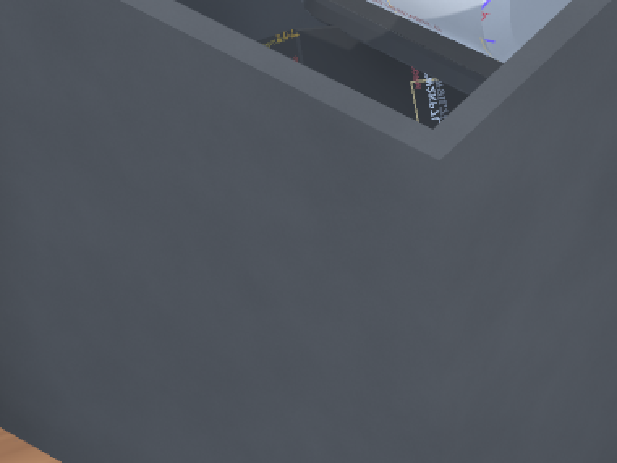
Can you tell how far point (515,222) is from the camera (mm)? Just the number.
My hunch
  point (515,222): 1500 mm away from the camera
1172
